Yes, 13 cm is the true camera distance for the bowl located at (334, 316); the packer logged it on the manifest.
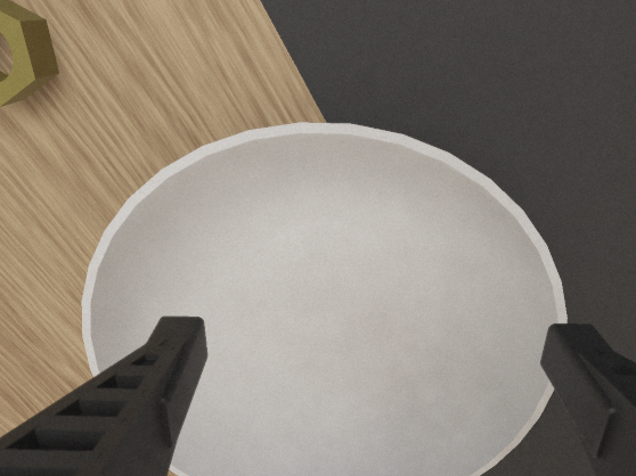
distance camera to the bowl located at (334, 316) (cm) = 13
